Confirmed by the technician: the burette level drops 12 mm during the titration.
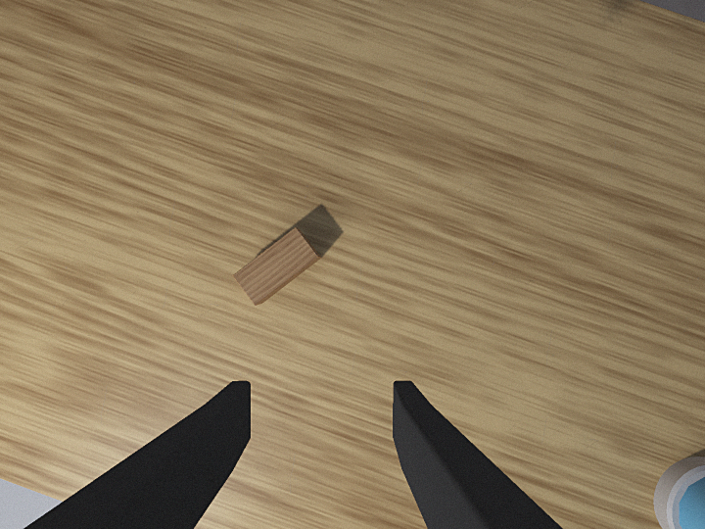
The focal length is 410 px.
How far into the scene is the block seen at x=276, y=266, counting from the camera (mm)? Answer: 387 mm
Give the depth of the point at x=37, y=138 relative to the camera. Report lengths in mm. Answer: 425 mm
